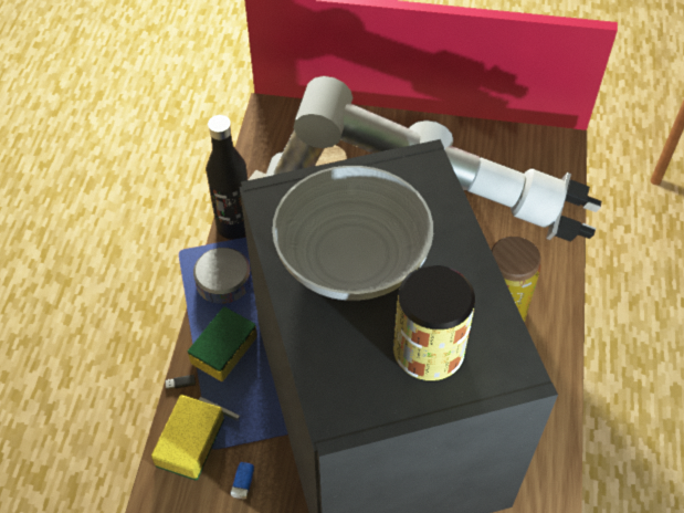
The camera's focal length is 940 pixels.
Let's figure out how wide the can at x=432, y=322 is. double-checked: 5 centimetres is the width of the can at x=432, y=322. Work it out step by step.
Real span ≈ 5.0 cm, as given
There's nothing to calculate: the width is 5.0 cm.
